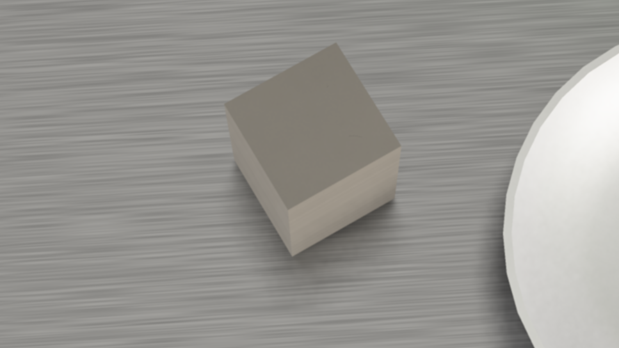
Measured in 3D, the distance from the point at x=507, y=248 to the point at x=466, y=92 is 7.7cm.
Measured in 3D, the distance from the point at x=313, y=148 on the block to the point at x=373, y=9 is 10.2cm.
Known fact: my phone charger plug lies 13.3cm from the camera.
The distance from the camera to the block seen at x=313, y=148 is 57.6cm.
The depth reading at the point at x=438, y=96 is 64.9cm.
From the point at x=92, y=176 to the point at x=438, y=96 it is 13.3cm.
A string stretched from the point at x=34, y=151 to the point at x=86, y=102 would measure 2.7cm.
